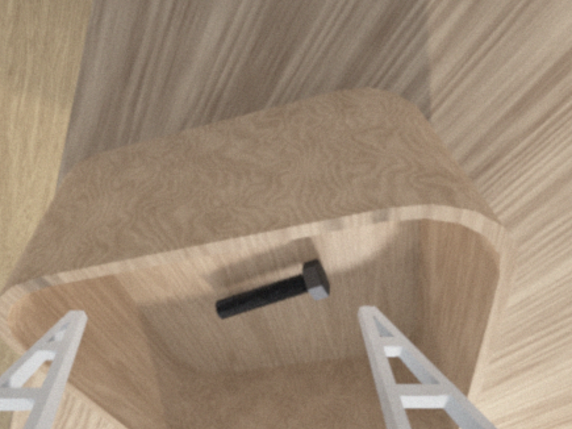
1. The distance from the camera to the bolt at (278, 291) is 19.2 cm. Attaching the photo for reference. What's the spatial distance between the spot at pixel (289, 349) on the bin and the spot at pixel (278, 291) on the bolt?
I get 7.9 cm.
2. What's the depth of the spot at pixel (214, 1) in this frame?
11.5 cm.
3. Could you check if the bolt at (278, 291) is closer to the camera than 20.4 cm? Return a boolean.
True
